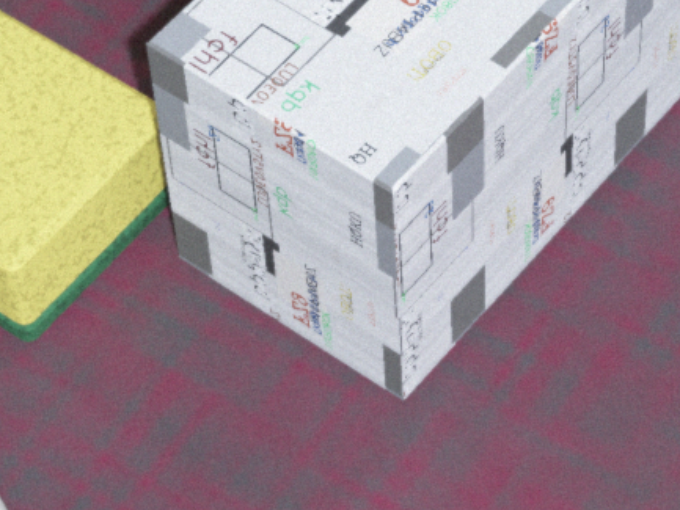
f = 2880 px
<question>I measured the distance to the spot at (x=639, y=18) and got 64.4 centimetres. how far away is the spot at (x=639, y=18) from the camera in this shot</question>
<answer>64.4 centimetres.</answer>
